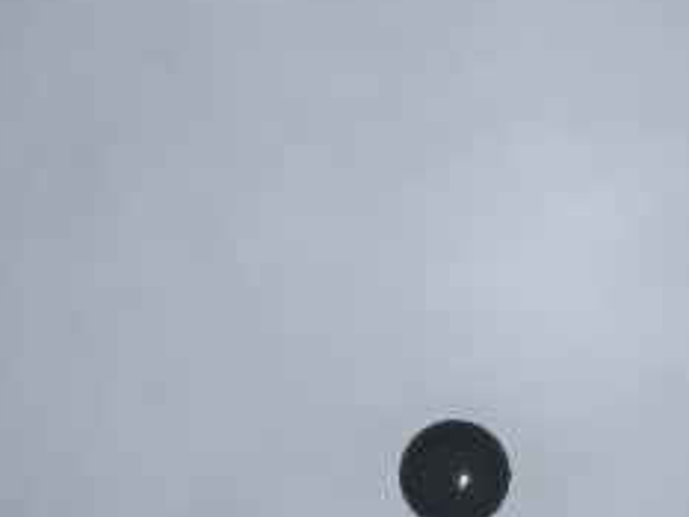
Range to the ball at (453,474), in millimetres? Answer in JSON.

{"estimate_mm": 140}

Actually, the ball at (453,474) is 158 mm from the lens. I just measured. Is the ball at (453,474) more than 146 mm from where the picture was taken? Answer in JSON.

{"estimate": true}

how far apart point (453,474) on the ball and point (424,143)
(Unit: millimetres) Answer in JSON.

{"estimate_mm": 117}

